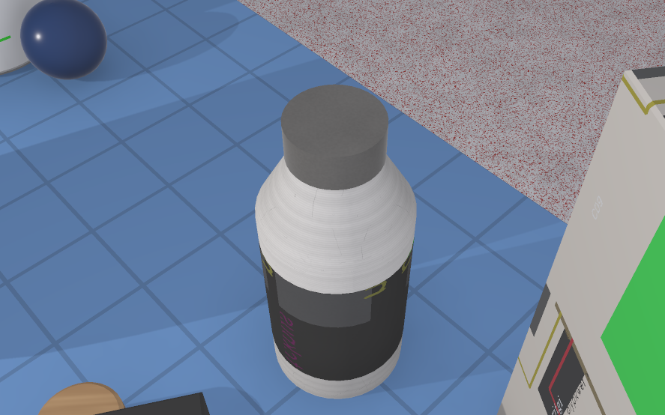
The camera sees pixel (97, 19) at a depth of 38.6 cm.
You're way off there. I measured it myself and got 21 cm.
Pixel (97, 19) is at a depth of 21 cm.
